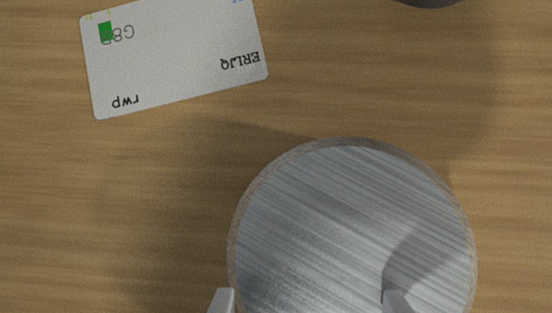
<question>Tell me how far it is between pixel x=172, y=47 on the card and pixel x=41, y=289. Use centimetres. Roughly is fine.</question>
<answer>Somewhere around 13 cm.</answer>
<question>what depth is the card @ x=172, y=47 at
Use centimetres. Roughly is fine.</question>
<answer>Roughly 17 cm.</answer>
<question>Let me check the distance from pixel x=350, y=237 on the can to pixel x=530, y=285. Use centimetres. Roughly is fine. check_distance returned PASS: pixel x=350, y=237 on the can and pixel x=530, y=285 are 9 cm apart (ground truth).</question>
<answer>It's 9 cm, as stated.</answer>
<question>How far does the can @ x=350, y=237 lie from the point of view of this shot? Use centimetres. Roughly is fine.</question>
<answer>The depth is 13 cm.</answer>
